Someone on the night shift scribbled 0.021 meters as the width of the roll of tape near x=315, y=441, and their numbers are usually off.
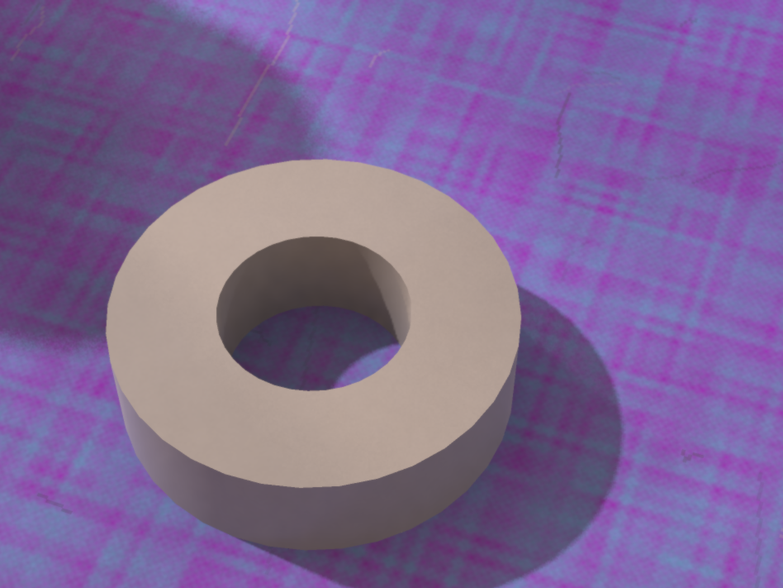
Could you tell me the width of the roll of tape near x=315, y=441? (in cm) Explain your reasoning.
Depth: about 25.4 cm
Edge pixels: (105, 334), (515, 373)
Apparent size = sqrt((515 - 105)^2 + (373 - 334)^2) = 412 px
Focal length: about 1590 px
Real size = depth * apparent size / focal length = 25.4 * 412 / 1590 = 6.6 cm
